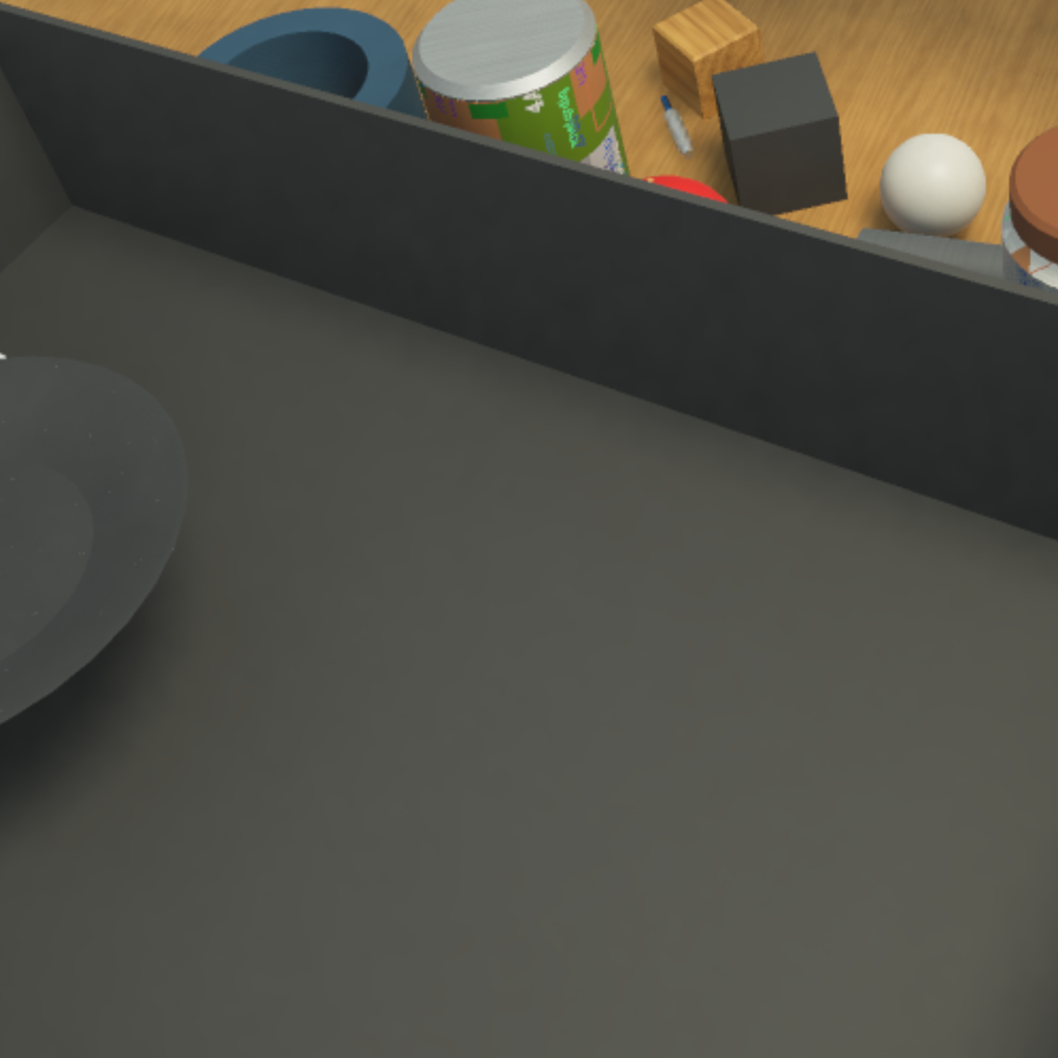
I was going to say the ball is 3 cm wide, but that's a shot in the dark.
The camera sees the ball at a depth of 73.3 cm.
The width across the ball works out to 4.1 cm.
